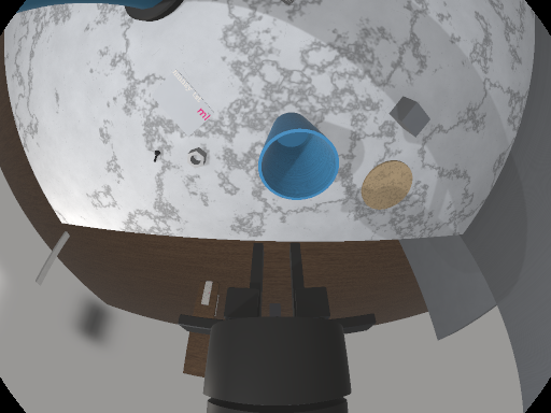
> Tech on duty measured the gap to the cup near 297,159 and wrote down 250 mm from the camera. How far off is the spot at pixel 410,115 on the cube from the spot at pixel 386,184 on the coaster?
Straight line: 137 mm.
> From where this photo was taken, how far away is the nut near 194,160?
The depth is 283 mm.
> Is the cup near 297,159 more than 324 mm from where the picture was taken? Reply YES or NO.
NO
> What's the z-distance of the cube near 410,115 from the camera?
The depth is 202 mm.
